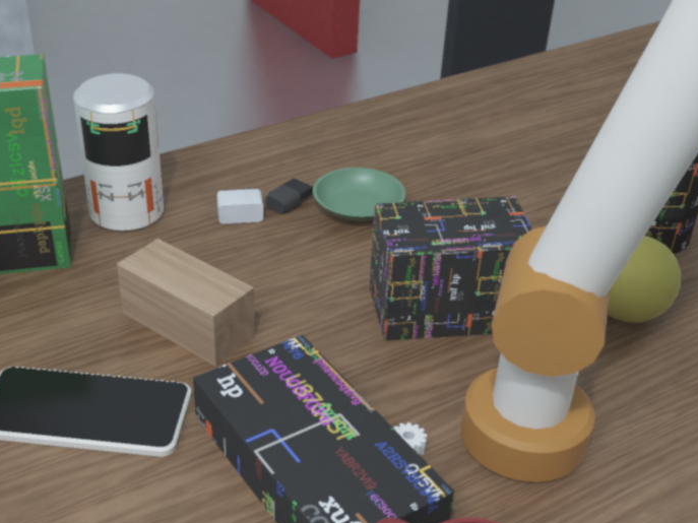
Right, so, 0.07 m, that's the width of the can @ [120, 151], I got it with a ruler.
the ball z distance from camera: 0.83 m
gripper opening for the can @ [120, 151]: 0.07 m
